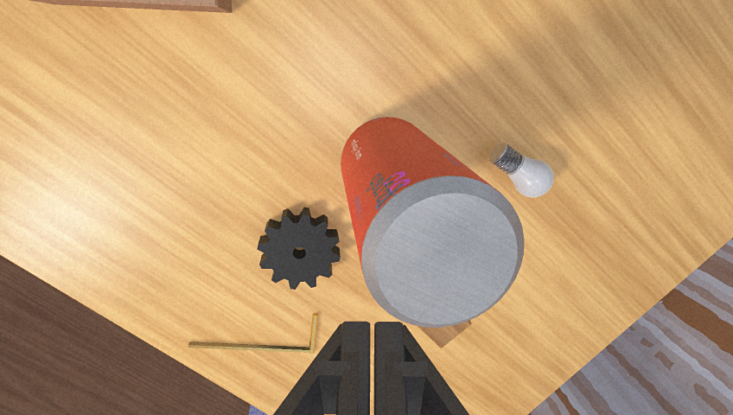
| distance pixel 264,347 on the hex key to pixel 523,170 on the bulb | 0.2 m |
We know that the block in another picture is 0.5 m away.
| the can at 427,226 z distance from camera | 0.13 m |
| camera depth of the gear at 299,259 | 0.27 m |
